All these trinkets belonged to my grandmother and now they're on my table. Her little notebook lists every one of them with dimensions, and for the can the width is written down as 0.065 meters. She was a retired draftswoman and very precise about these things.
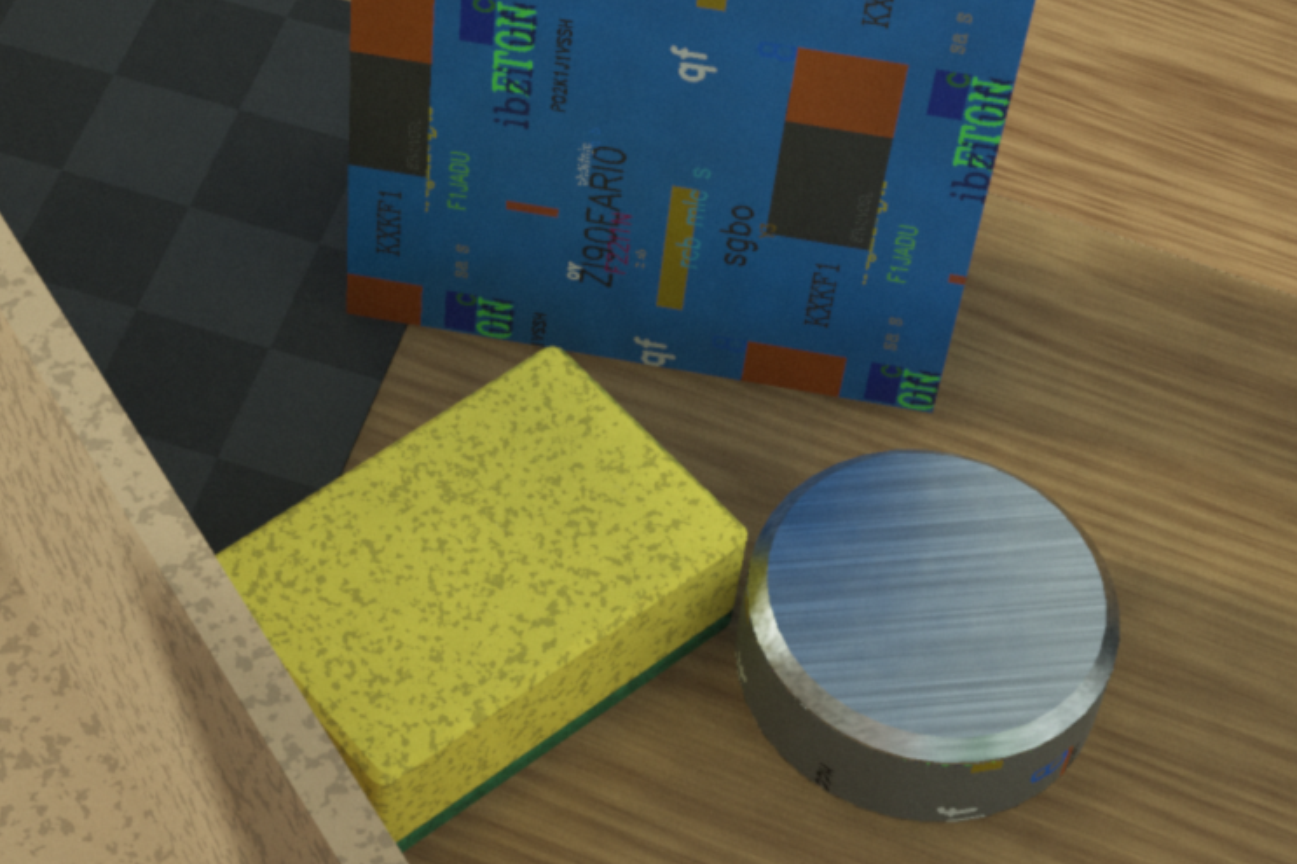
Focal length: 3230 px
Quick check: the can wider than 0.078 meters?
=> no
